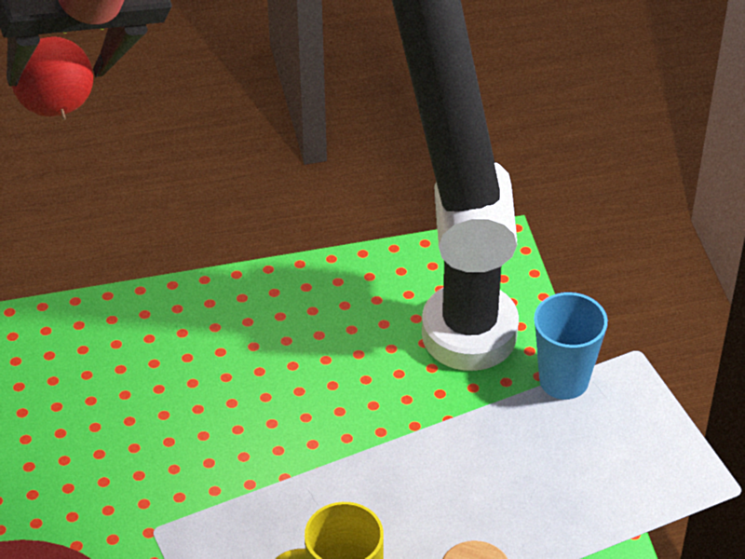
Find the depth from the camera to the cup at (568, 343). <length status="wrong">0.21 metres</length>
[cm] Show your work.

True size ≈ 11.2 cm
Opposite edges: (570, 293), (570, 399)
Size in the image = 399 − 293 = 106 px
Focal length ≈ 1910 px
Depth = focal length × true size ÷ size in the image = 1910 × 11.2 ÷ 106 = 201.8 cm
